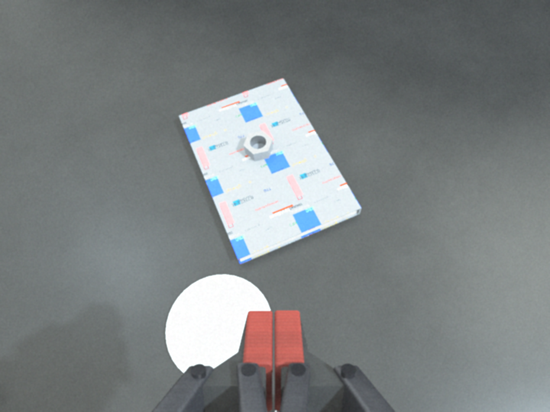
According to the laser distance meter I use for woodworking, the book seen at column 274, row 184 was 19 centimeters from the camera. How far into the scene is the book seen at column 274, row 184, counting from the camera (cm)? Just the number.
19
